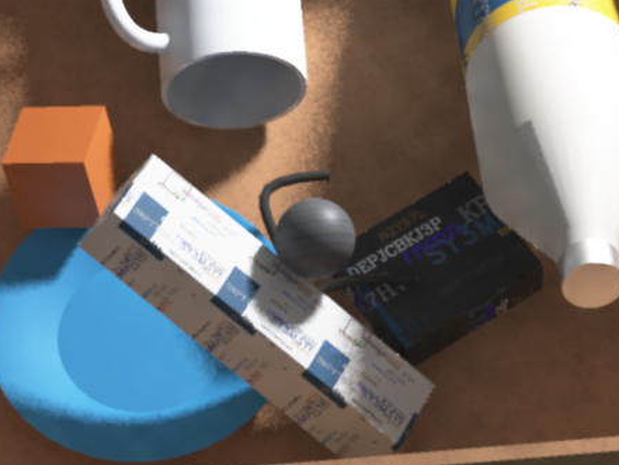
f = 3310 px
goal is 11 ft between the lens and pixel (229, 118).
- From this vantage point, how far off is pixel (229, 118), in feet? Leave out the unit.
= 5.8
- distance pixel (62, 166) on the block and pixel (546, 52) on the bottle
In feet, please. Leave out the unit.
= 0.8
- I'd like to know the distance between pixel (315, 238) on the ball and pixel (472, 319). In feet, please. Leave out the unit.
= 0.4
